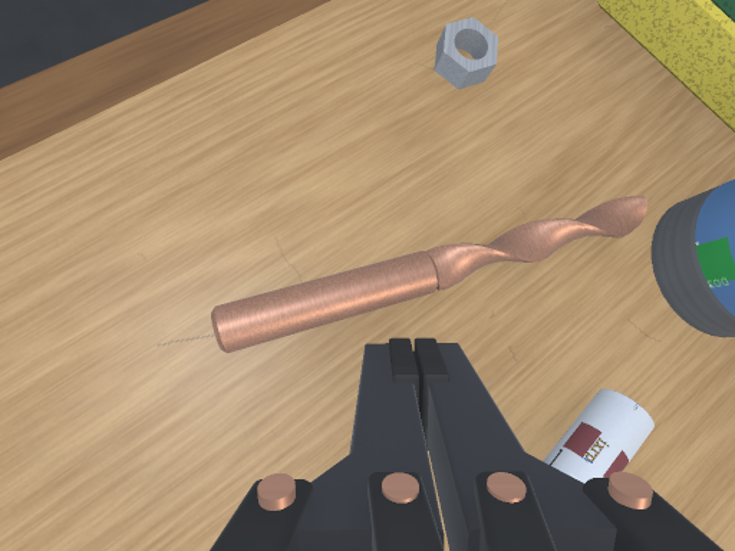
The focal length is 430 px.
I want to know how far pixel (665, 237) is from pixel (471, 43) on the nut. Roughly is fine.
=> 3 inches
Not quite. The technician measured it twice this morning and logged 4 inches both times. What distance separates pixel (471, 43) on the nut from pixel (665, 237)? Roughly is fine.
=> 4 inches
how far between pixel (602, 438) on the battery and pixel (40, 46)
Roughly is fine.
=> 53 inches
